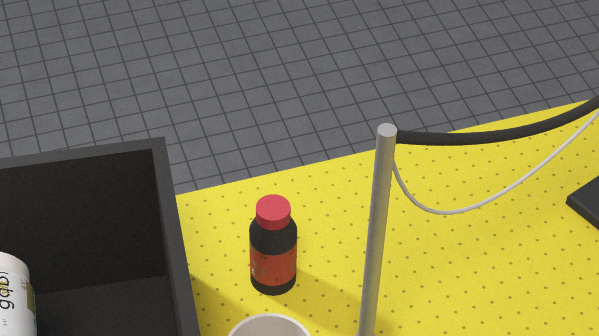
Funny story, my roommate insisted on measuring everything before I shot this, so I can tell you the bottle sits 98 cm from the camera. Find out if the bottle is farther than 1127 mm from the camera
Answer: no
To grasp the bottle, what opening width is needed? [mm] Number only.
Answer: 41
